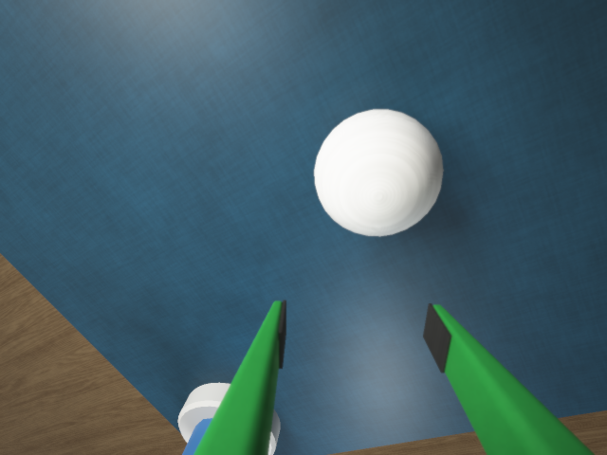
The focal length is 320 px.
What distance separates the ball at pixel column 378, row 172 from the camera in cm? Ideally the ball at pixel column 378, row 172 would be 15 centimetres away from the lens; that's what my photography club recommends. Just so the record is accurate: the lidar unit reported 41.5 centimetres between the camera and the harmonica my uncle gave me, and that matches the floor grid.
~12.1 centimetres
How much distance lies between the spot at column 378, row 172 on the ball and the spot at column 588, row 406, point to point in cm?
~24.4 centimetres
